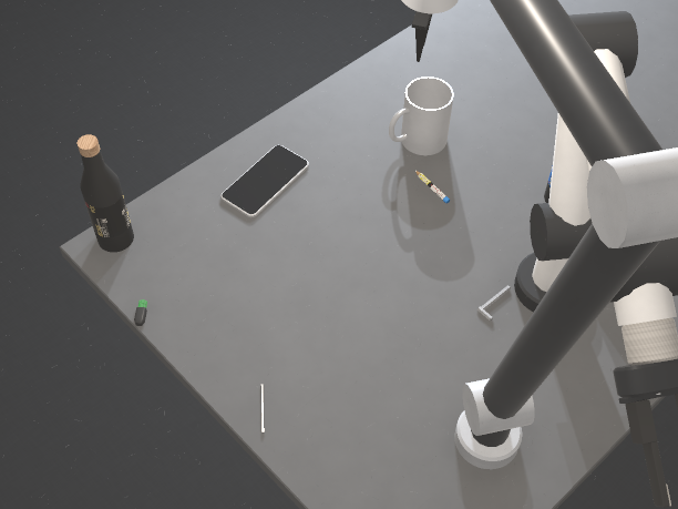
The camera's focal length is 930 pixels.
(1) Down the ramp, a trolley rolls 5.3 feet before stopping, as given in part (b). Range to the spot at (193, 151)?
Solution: 9.6 feet
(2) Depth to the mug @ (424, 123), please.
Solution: 5.3 feet
